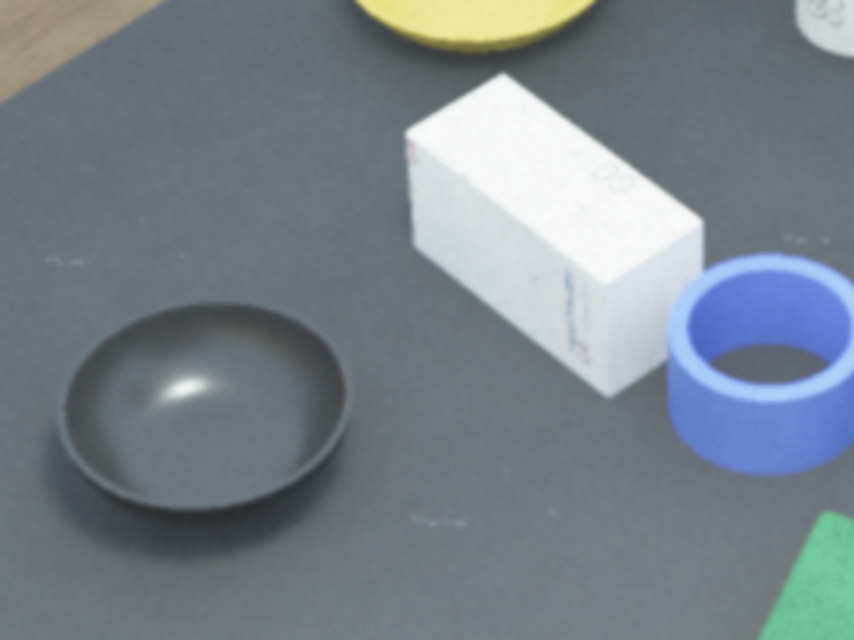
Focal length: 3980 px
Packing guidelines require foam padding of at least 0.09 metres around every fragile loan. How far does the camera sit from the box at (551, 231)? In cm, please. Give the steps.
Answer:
Physical span ≈ 14.9 cm
Edges: (419, 126), (666, 318)
Span in the image = √((666 - 419)² + (318 - 126)²) = 313 px
Distance from the camera = focal length × physical span / span in the image = 3980 × 14.9 / 313 = 189.5 cm
